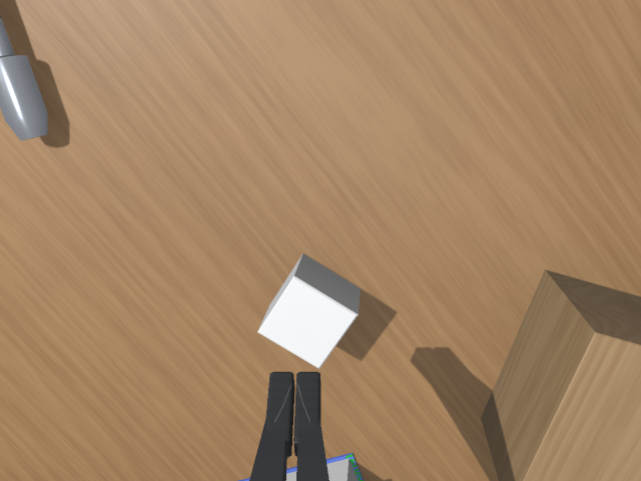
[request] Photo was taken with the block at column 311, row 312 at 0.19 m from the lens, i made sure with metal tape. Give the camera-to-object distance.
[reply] The camera is 0.19 m from the block at column 311, row 312.
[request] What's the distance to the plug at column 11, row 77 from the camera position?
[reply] The camera is 0.187 m from the plug at column 11, row 77.
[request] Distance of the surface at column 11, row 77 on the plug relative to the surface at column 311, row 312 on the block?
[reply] 0.131 m
